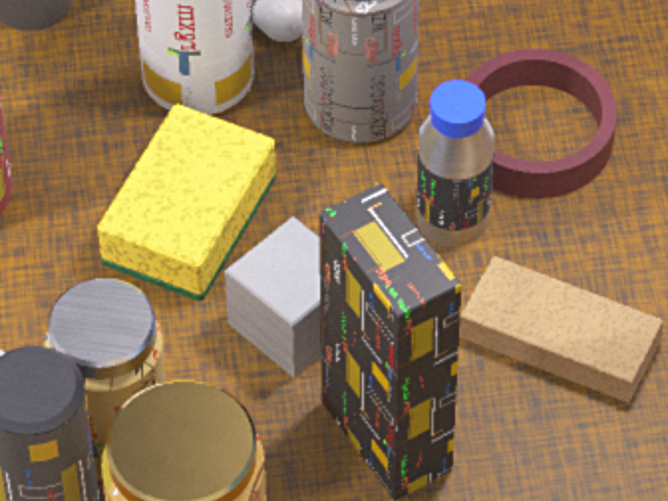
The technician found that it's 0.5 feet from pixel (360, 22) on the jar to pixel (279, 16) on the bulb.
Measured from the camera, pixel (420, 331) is 6 feet away.
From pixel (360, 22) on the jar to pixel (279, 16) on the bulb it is 0.5 feet.
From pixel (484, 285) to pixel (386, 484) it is 0.5 feet.
